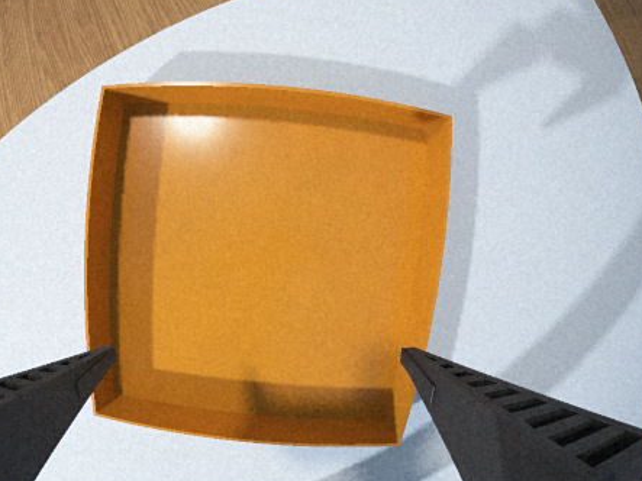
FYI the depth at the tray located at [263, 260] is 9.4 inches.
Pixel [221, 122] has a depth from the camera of 9 inches.
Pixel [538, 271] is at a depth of 11 inches.
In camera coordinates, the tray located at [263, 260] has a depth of 9.4 inches.
